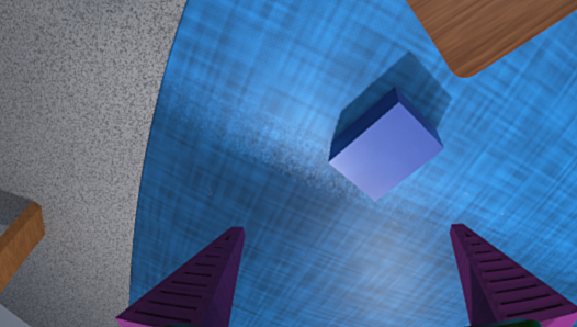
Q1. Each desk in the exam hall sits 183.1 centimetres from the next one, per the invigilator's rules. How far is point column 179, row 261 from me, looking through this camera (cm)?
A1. Approximately 31.4 centimetres.

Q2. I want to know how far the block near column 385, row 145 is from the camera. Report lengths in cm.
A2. Approximately 18.8 centimetres.

